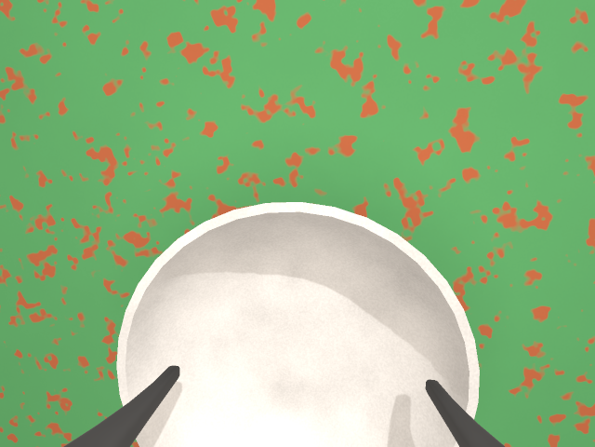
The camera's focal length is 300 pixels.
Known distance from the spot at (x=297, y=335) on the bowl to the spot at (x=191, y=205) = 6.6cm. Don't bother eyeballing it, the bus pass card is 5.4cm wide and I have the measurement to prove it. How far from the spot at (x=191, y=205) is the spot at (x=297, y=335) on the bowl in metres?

I'll go with the given 0.066 m.

